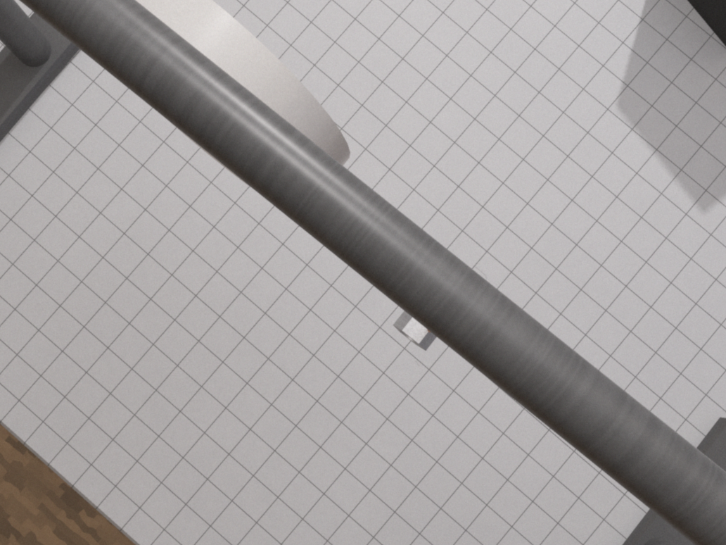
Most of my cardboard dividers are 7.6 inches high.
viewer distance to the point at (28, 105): 20.9 inches.
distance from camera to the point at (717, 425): 20.9 inches.
